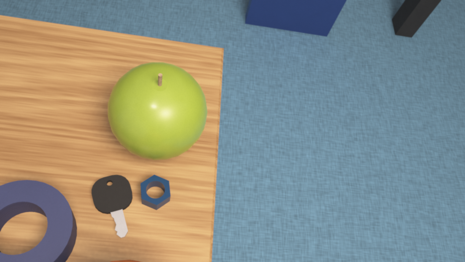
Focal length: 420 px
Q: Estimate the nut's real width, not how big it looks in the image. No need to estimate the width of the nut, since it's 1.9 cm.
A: The stated value is 1.9 cm.
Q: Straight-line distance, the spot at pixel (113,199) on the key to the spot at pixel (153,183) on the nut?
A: It comes to 2.9 cm.
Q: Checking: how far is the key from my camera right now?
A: It's 27.9 cm away.
